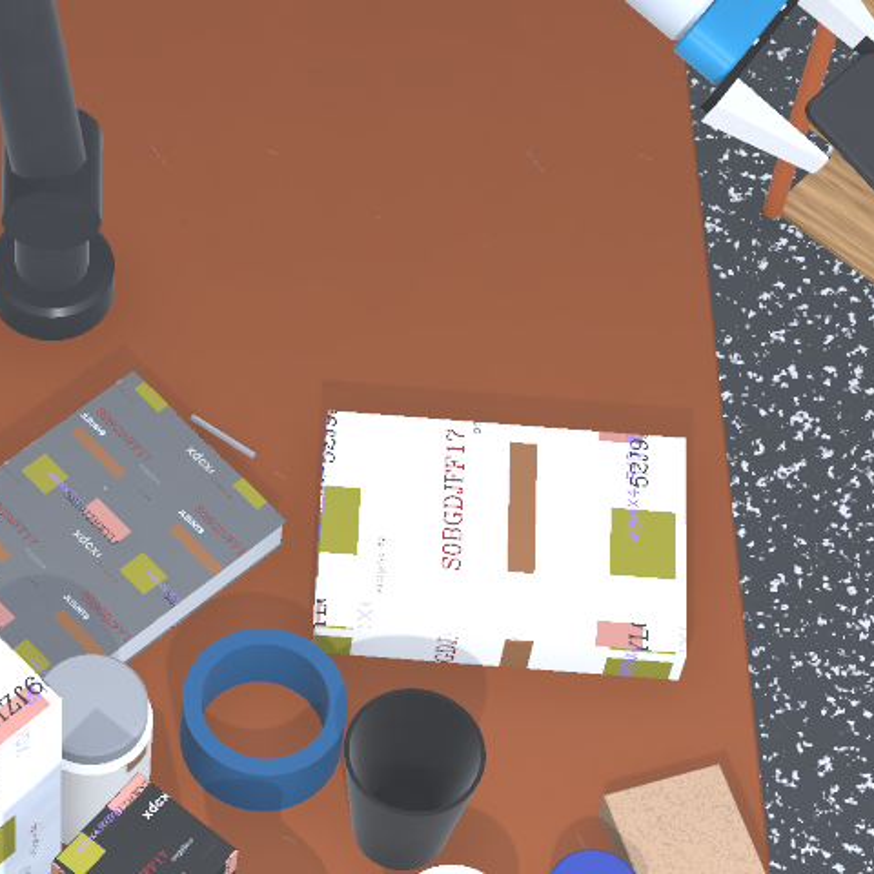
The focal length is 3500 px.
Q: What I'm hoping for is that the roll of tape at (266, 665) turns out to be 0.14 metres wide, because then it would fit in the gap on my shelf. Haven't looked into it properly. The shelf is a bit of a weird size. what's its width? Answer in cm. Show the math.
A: Depth: about 205.2 cm
Opposite edges: (181, 720), (345, 720)
Span in the image = 345 - 181 = 164 px
True span = depth * span in the image / focal length = 205.2 * 164 / 3500 = 9.6 cm
